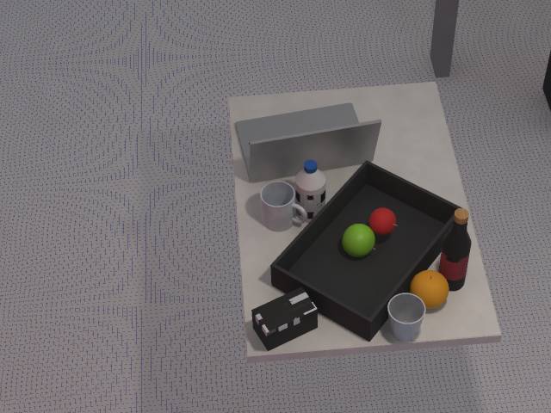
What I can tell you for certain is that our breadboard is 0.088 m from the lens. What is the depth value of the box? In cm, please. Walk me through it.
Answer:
Physical span ~ 13.5 cm
Endpoints: (256, 332), (313, 304)
Span in the image = sqrt((313 - 256)**2 + (332 - 304)**2) = 64 px
Focal length ~ 1070 px
Depth = focal length * physical span / span in the image = 1070 * 13.5 / 64 = 225.7 cm
